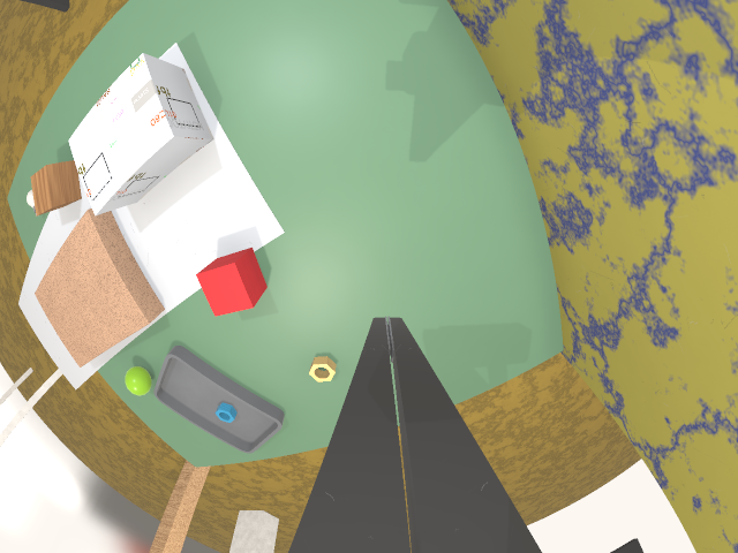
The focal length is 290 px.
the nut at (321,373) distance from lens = 12.1 in
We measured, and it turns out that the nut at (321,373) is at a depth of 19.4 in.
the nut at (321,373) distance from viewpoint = 19.4 in
